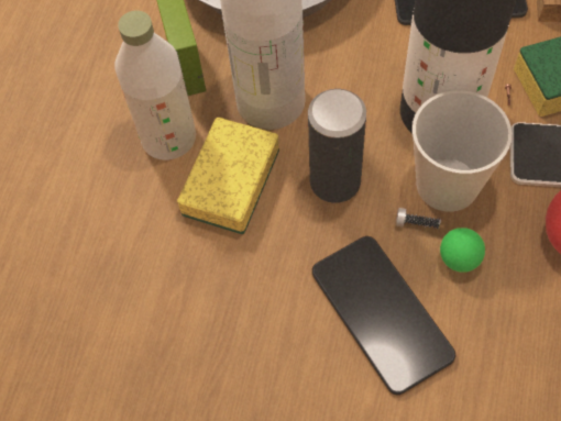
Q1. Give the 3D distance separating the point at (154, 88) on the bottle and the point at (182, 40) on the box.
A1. It comes to 10.4 cm.

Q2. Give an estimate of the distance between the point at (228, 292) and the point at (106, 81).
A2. About 29.7 cm, straight-line.

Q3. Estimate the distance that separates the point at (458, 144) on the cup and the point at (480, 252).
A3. Close to 12.5 cm.

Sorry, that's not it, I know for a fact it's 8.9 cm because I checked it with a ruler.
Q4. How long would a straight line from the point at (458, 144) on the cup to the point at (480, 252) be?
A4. That's given as 8.9 cm.

